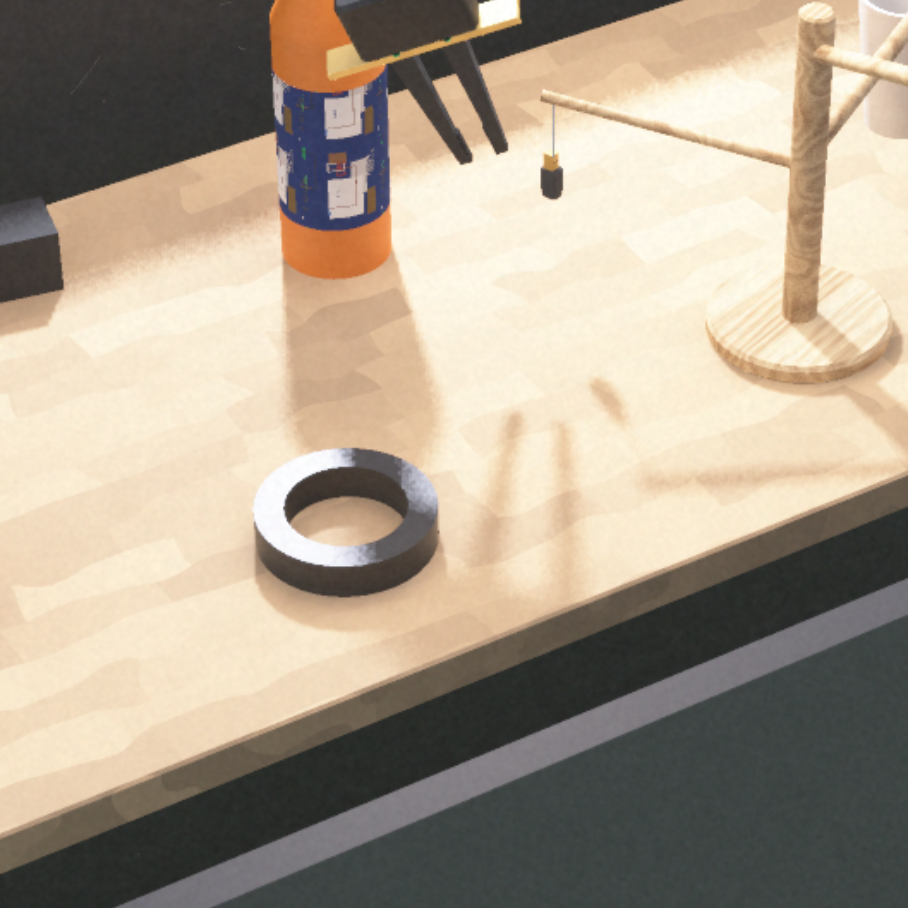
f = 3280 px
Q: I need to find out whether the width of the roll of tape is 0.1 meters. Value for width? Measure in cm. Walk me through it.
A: Depth ≈ 198.1 cm
Endpoints: (254, 522), (438, 522)
Size in the image = 438 - 254 = 184 px
Real size = depth × size in the image / focal length = 198.1 × 184 / 3280 = 11.1 cm
